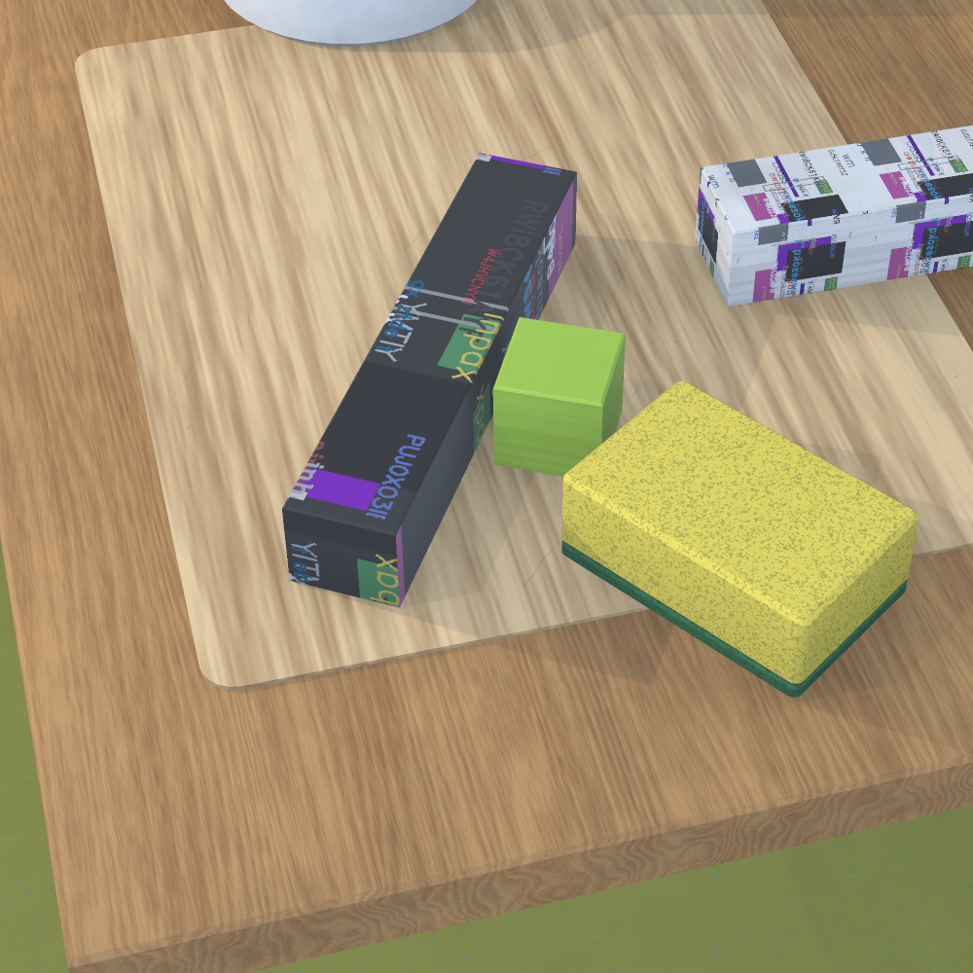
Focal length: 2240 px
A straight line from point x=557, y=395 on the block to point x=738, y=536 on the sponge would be 90 mm long.
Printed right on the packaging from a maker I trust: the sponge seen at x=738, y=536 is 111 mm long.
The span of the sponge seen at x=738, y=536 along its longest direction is 111 mm.
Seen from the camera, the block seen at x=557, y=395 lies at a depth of 789 mm.
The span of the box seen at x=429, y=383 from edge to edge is 51 mm.
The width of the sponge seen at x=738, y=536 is 75 mm.
